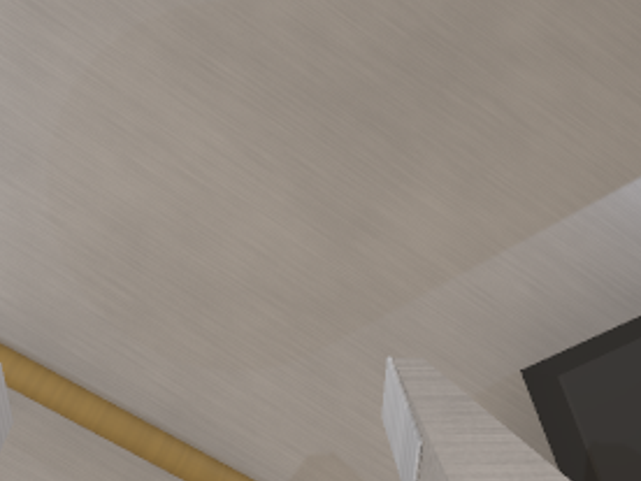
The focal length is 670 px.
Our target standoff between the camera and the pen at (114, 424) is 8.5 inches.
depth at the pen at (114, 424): 7.5 inches
